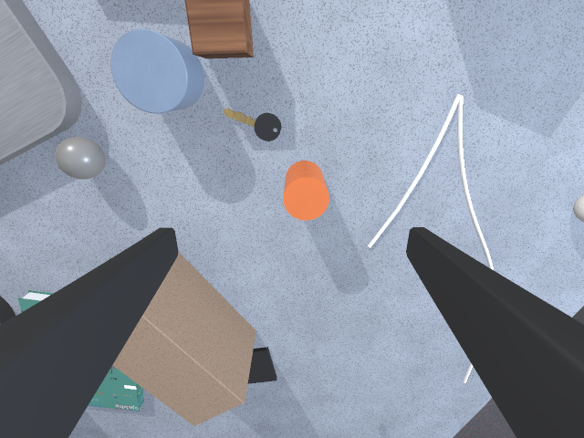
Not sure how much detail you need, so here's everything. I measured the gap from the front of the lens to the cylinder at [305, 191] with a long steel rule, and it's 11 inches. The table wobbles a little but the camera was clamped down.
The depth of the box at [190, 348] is 12.5 inches.
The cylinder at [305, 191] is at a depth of 11 inches.
